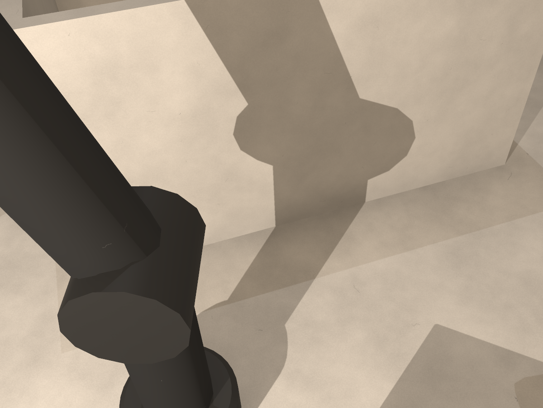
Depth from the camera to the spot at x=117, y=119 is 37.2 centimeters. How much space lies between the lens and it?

The z-distance from the camera to the spot at x=117, y=119 is 37.2 centimeters.

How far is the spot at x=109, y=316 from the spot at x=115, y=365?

From the spot at x=109, y=316 to the spot at x=115, y=365 it is 19 centimeters.

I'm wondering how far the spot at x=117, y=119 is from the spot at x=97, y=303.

The Euclidean distance from the spot at x=97, y=303 to the spot at x=117, y=119 measures 17.9 centimeters.

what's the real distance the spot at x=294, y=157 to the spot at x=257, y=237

The segment joining the spot at x=294, y=157 and the spot at x=257, y=237 has a length of 8.4 centimeters.

